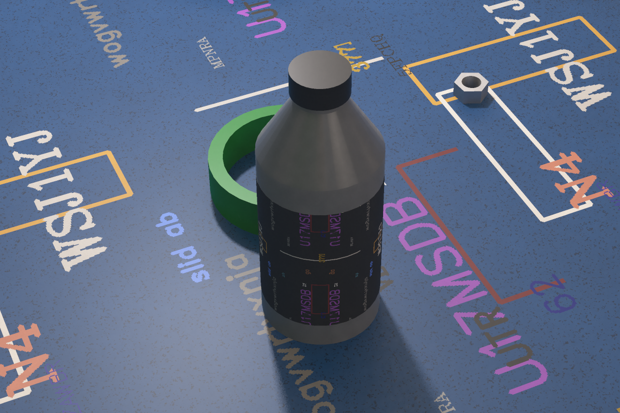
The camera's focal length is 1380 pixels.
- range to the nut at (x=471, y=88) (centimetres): 87.9
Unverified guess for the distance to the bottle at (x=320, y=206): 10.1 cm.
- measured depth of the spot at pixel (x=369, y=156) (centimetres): 66.7
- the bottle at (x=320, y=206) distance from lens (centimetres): 66.7
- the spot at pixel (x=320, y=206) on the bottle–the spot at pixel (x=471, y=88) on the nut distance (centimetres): 24.5
